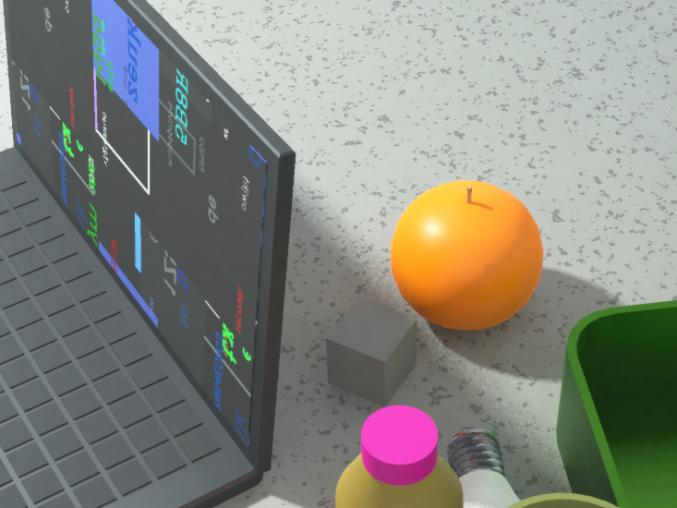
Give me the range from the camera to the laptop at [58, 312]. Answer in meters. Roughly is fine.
0.77
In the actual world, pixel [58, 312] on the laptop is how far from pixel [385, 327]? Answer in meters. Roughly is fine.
0.18
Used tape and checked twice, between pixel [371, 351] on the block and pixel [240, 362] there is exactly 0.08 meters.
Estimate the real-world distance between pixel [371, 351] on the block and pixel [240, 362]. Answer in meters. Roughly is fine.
0.08
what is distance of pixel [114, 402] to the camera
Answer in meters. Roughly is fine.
0.72
